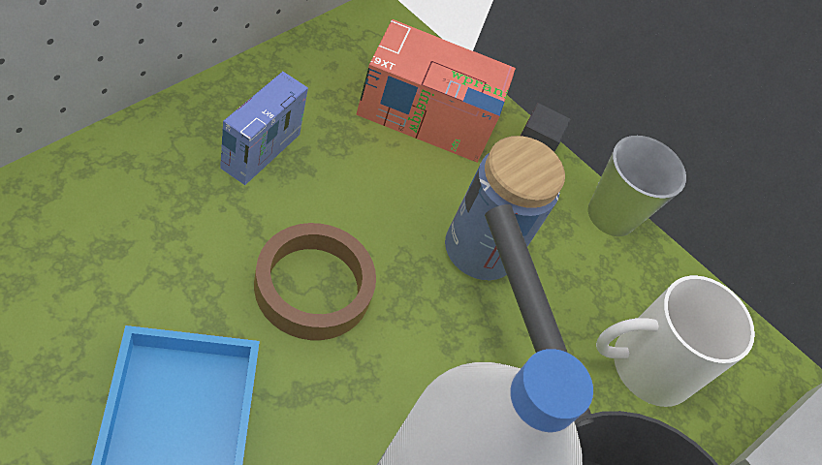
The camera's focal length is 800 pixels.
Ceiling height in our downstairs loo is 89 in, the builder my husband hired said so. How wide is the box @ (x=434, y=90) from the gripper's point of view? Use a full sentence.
The width of the box @ (x=434, y=90) is 5.1 in.
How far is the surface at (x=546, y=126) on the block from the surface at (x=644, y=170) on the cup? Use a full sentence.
Taking depth into account, the surface at (x=546, y=126) on the block and the surface at (x=644, y=170) on the cup are 4.1 in apart.
